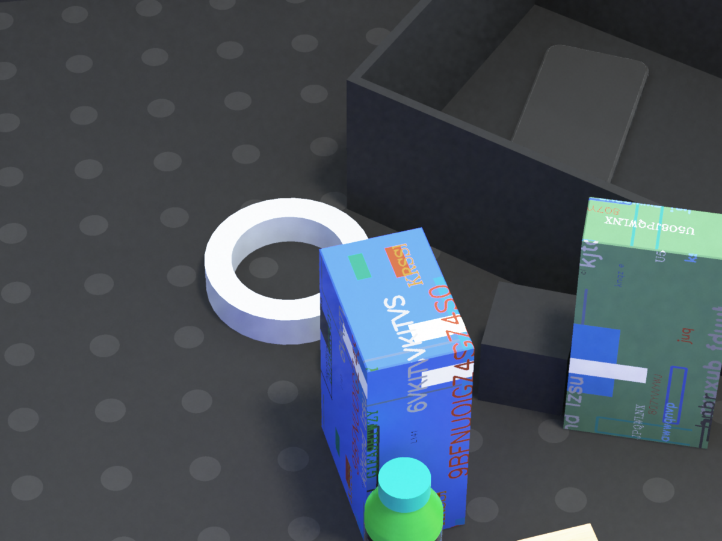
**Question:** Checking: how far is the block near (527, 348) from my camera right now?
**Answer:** about 1.5 m

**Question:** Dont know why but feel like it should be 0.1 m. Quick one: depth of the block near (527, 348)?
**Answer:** about 1.5 m

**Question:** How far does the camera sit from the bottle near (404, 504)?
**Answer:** about 1.36 m

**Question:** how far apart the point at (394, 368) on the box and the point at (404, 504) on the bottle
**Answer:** about 0.08 m

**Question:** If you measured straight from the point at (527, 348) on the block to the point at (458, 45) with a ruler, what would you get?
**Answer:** about 0.29 m

